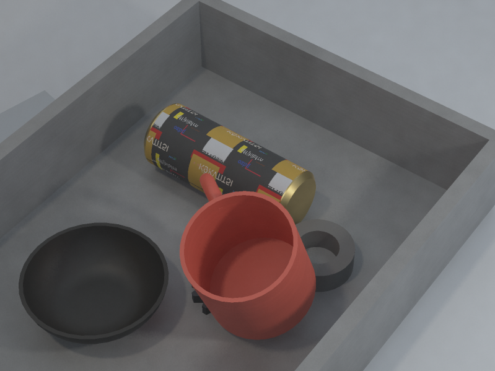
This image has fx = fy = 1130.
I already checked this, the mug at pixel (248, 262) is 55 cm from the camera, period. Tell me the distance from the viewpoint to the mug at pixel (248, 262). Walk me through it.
Depth: about 55.0 cm (given)
So the depth is 55.0 cm.
